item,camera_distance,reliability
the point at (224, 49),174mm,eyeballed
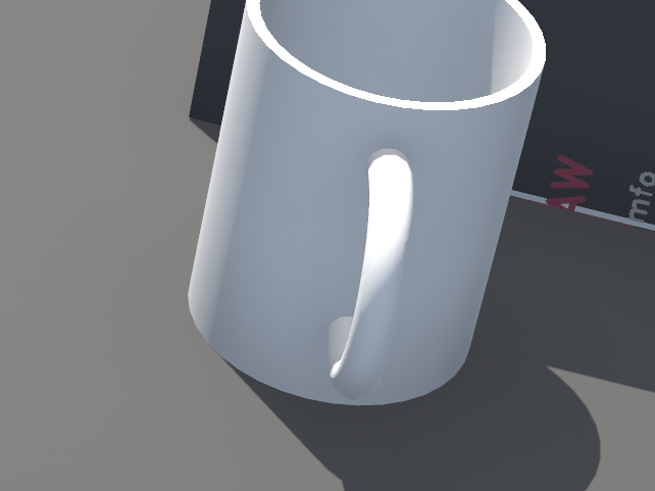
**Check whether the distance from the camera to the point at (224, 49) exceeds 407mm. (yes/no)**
yes

